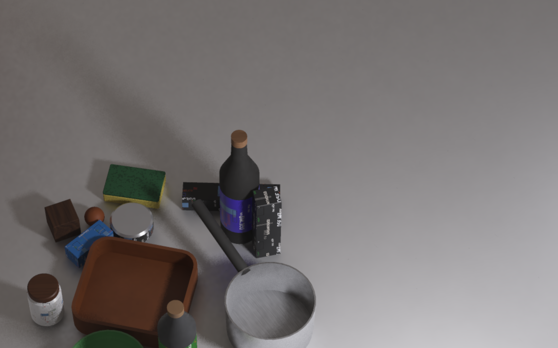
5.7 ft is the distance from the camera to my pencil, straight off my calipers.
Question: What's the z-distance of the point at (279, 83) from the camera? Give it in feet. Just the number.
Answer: 11.8

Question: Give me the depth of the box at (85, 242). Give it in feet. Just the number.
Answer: 10.9

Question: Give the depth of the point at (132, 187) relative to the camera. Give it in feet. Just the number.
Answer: 11.2

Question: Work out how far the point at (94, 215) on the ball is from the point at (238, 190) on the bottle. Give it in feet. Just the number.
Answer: 1

